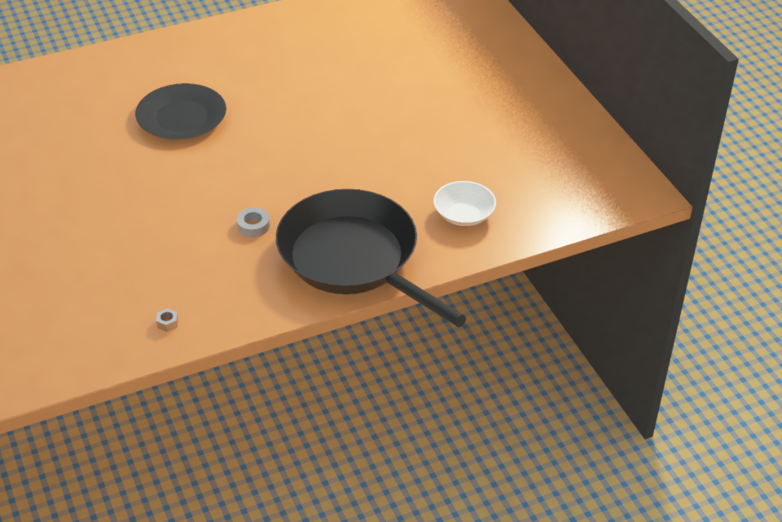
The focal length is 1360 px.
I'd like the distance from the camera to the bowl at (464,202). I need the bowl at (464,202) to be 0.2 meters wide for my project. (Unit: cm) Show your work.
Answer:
Actual size: about 10.8 cm
Opposite edges: (434, 203), (495, 203)
Size in pixels = 495 - 434 = 61 px
Distance = focal length * actual size / size in pixels = 1360 * 10.8 / 61 = 240.8 cm
